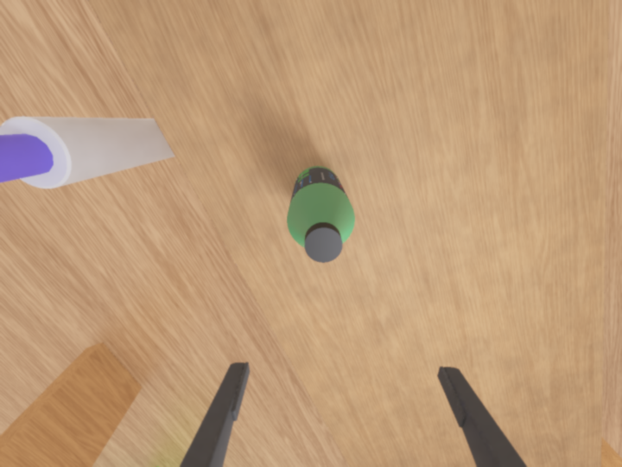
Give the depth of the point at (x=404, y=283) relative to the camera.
approximately 449 millimeters
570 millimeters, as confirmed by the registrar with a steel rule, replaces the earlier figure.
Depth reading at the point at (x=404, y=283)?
570 millimeters
